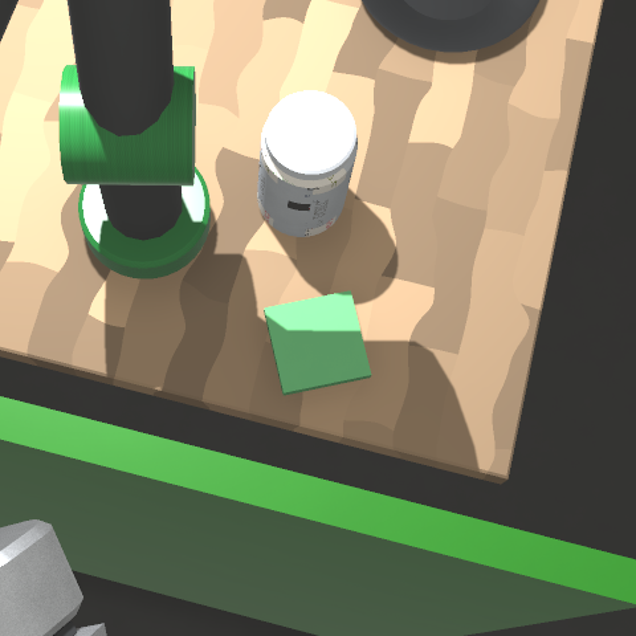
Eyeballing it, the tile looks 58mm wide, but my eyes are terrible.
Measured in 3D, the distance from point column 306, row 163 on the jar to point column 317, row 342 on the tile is 153mm.
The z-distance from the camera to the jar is 864mm.
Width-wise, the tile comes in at 67mm.
